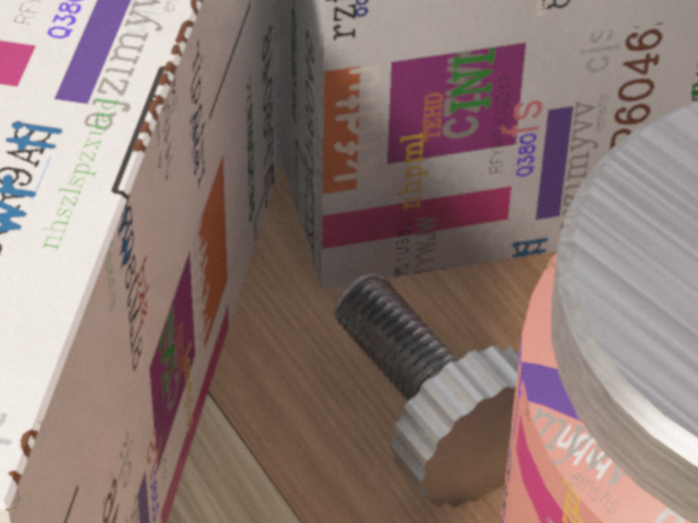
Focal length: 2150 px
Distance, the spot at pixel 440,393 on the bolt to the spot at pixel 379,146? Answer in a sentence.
The 3D distance between the spot at pixel 440,393 on the bolt and the spot at pixel 379,146 comes to 5.2 centimetres.
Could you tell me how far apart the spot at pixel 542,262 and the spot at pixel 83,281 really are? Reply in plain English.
Straight-line distance, the spot at pixel 542,262 to the spot at pixel 83,281: 14.5 centimetres.
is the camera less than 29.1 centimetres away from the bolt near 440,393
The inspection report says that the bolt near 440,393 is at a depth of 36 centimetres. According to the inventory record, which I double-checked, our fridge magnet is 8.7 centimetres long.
no
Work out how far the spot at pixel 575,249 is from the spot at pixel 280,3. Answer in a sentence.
From the spot at pixel 575,249 to the spot at pixel 280,3 it is 13.6 centimetres.
